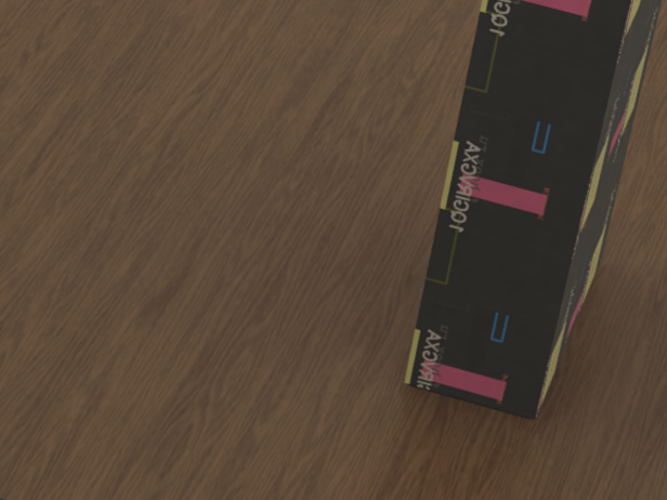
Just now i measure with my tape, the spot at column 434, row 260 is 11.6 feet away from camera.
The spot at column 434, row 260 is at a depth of 11.6 feet.
